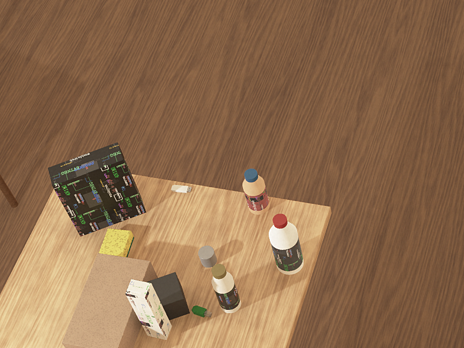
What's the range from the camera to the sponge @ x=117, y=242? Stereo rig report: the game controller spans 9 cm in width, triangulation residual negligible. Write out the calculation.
Physical size ~ 6.8 cm
Edges: (103, 240), (131, 244)
Size in the image = sqrt((131 - 103)**2 + (244 - 240)**2) = 28 px
Focal length ~ 930 px
Depth = focal length * physical size / size in the image = 930 * 6.8 / 28 = 225.9 cm
